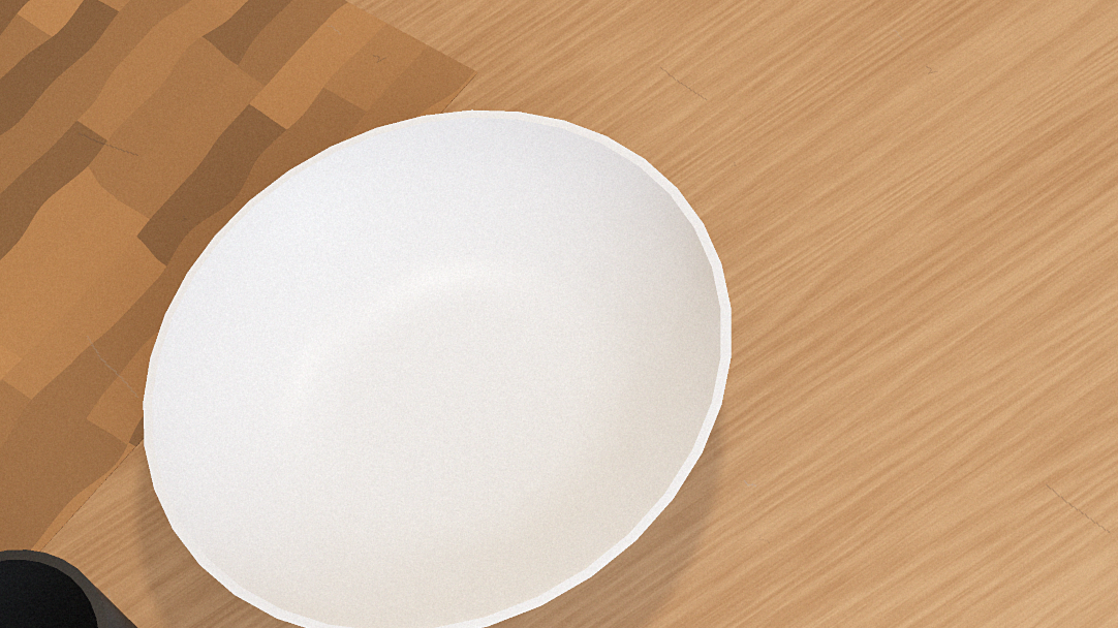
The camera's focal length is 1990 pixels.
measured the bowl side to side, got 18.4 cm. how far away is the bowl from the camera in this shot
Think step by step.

Real size ≈ 18.4 cm (as stated)
Edges: (195, 557), (680, 193)
Size in the image = √((680 − 195)² + (557 − 193)²) = 606 px
Depth = focal length × real size ÷ size in the image = 1990 × 18.4 ÷ 606 = 60.4 cm
